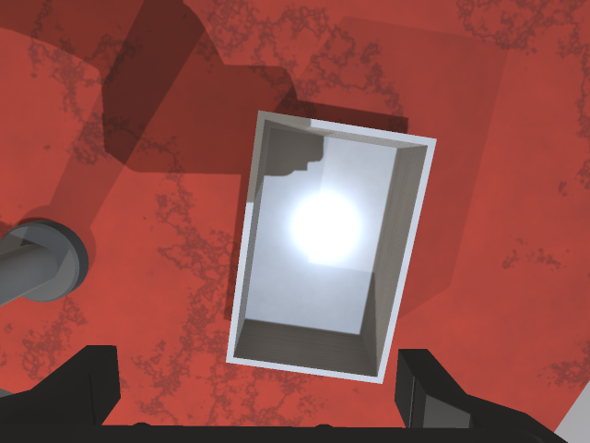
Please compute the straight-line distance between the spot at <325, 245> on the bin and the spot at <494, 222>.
The vector from the spot at <325, 245> on the bin to the spot at <494, 222> has a length of 19.2 cm.
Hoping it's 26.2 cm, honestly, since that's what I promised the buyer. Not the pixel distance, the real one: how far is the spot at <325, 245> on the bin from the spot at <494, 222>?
The straight-line distance between the spot at <325, 245> on the bin and the spot at <494, 222> is 19.2 cm.
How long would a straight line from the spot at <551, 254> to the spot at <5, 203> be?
In the real scene, the spot at <551, 254> and the spot at <5, 203> are separated by 61.8 cm, point to point.
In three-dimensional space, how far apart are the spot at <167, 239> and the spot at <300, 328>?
In the real scene, the spot at <167, 239> and the spot at <300, 328> are separated by 18.5 cm, point to point.
